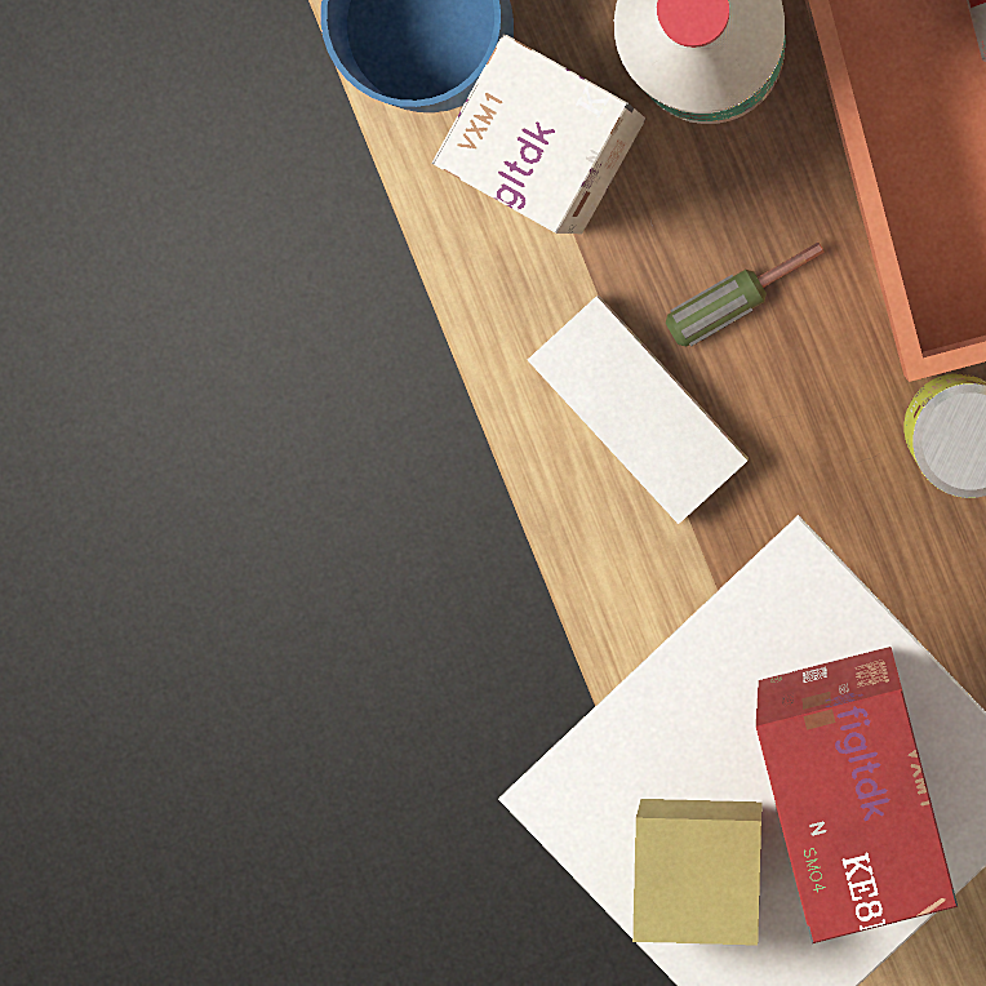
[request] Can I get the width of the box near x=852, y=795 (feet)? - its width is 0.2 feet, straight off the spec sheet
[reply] 0.2 feet.
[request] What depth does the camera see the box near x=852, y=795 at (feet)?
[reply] 4.9 feet.
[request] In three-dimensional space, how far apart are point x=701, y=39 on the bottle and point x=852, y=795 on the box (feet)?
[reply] 1 foot.
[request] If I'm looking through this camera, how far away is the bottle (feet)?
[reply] 5 feet.
